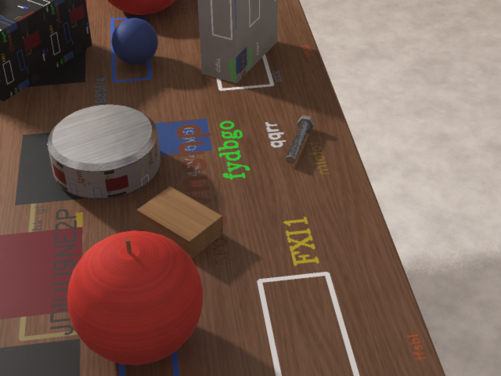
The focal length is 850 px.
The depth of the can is 63.8 centimeters.
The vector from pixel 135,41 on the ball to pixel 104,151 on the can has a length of 16.8 centimeters.
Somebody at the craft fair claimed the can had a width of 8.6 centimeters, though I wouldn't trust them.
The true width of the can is 8.2 centimeters.
